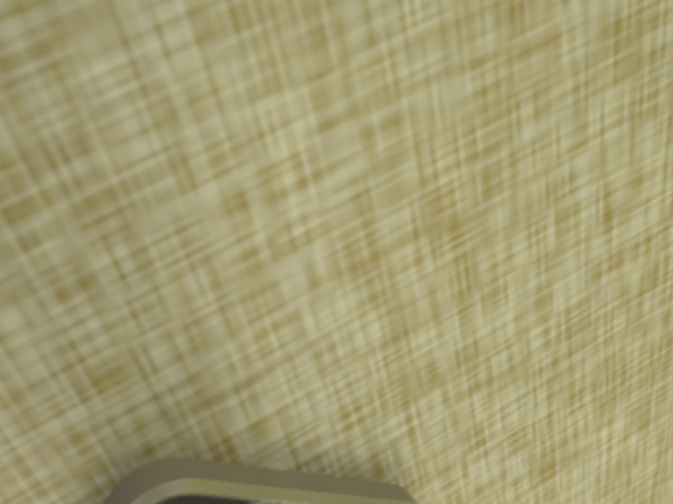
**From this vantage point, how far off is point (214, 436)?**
Relative to the camera, point (214, 436) sits at a depth of 5.1 inches.

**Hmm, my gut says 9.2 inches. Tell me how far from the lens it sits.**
The camera is separated from point (214, 436) by 5.1 inches.

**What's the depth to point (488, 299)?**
The range from the camera to point (488, 299) is 5.8 inches.

